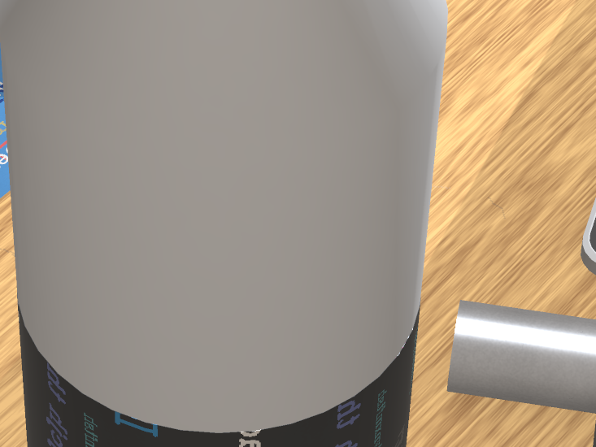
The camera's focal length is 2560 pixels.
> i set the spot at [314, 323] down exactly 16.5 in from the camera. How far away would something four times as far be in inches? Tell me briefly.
That would be 66 in.
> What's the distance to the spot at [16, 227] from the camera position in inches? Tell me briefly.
The camera is separated from the spot at [16, 227] by 17.1 in.
